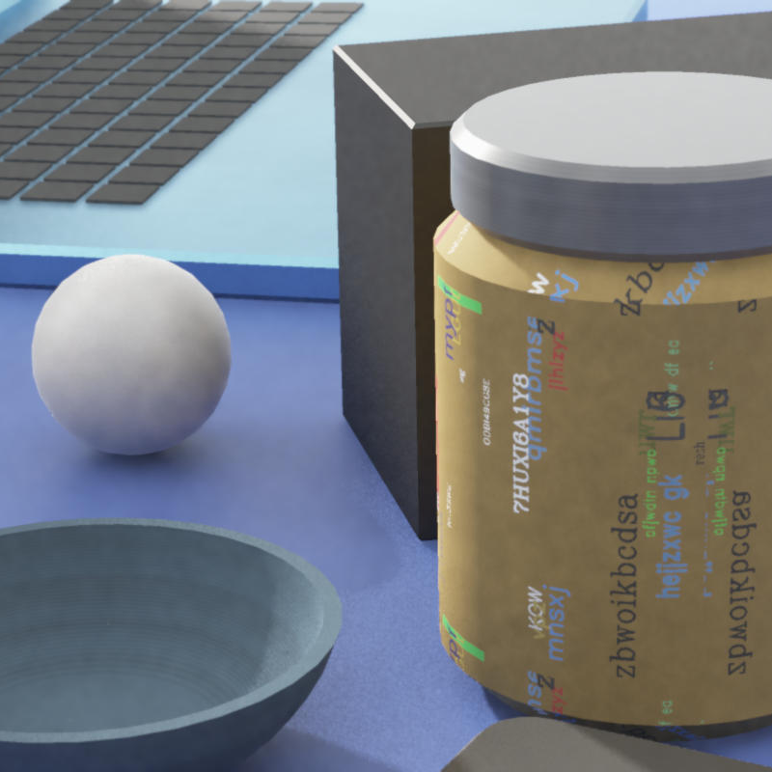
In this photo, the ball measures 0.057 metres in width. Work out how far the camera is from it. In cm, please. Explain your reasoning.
Real size = 5.7 cm (from the question)
Edge pixels: (32, 355), (231, 355)
Size in pixels = 231 - 32 = 199 px
Focal length ~ 2580 px
Distance from the camera = focal length * real size / size in pixels = 2580 * 5.7 / 199 = 73.9 cm
